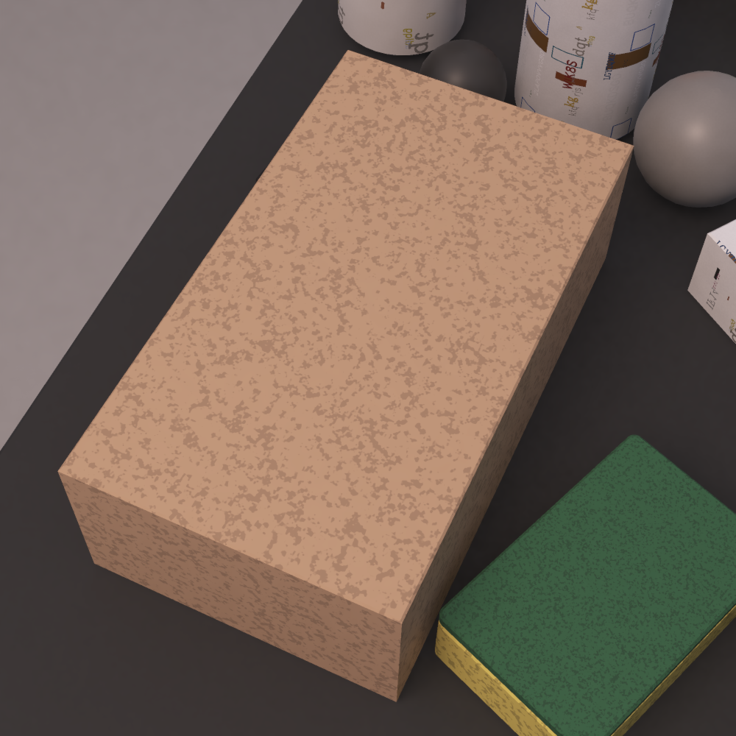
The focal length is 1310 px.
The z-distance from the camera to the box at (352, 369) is 43.6 cm.
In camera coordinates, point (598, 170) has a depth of 48.5 cm.
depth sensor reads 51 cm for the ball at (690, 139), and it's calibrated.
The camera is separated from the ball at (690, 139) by 51 cm.
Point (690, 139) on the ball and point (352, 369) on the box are 18.1 cm apart.
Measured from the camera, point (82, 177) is 167.2 cm away.
